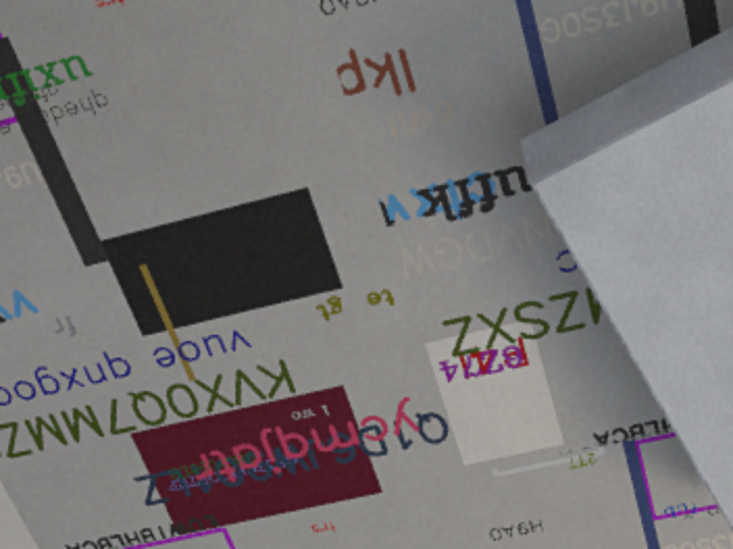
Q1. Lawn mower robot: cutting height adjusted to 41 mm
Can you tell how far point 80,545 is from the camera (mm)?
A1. 326

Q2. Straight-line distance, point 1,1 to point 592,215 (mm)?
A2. 156

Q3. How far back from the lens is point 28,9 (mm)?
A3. 246

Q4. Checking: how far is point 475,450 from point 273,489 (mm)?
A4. 65

